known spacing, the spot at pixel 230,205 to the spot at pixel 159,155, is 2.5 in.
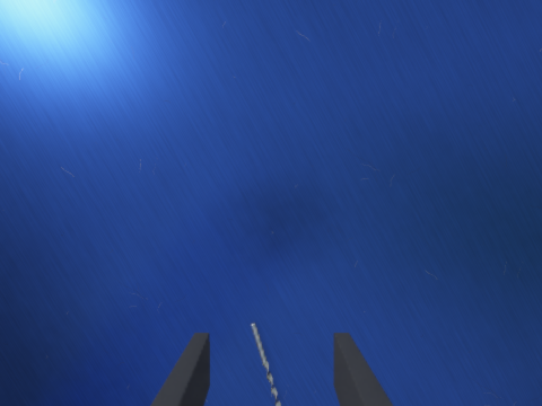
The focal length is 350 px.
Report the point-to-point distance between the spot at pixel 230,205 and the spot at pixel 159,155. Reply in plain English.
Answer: No need to estimate: it's 2.5 in.
